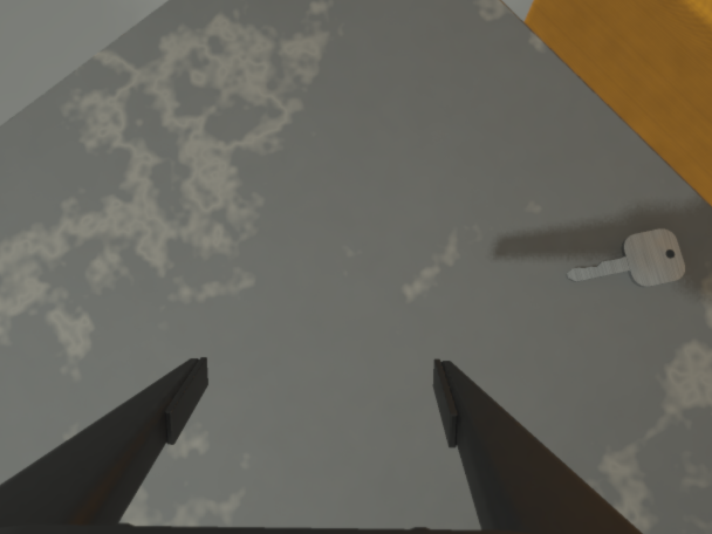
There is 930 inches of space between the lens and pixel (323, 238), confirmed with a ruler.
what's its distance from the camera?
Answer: That 930 inches doesn't fit this picture. I'd estimate 10.6 inches.
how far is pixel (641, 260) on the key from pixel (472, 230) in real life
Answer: 2.9 inches
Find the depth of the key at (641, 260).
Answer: 10.3 inches
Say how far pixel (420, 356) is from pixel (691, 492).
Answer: 4.8 inches
